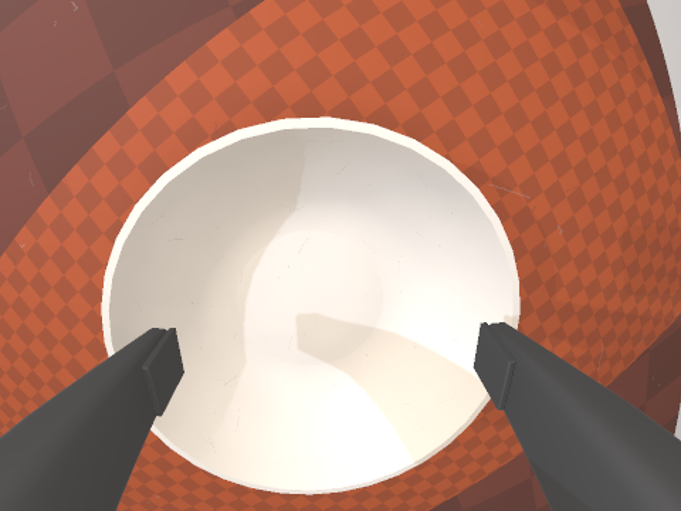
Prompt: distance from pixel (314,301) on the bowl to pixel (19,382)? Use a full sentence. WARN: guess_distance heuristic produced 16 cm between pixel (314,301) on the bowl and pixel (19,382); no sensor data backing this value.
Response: As the crow flies, pixel (314,301) on the bowl to pixel (19,382) is 18.1 cm.

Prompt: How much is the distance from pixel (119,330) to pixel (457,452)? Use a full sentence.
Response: The distance from pixel (119,330) to pixel (457,452) is 19.9 cm.

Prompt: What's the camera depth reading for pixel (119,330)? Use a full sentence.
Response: Pixel (119,330) sits 12.9 cm from the camera.

